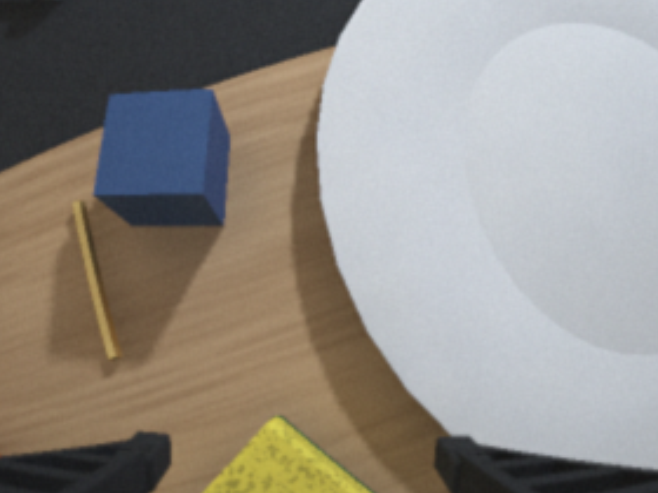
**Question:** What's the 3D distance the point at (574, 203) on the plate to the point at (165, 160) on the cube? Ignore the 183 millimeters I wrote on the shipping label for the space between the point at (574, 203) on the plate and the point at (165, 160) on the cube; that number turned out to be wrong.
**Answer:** ~153 millimeters

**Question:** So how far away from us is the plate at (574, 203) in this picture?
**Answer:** The depth is 189 millimeters.

